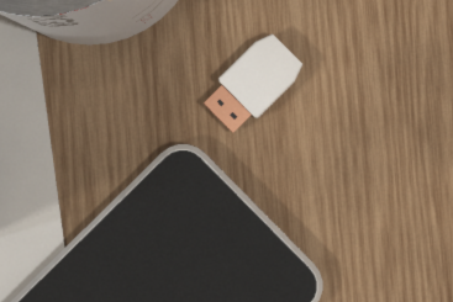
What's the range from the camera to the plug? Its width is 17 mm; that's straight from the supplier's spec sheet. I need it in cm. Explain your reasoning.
Real size = 1.7 cm (from the question)
Edge pixels: (233, 64), (272, 103)
Size in pixels = √((272 − 233)² + (103 − 64)²) = 55 px
Focal length ≈ 1300 px
Distance = focal length × real size / size in pixels = 1300 × 1.7 / 55 = 40.2 cm
